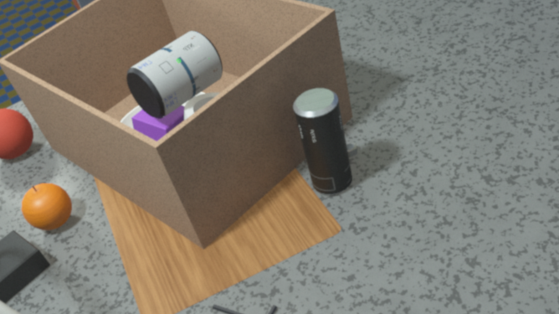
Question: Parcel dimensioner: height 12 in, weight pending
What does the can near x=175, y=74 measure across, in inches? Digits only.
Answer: 2.8

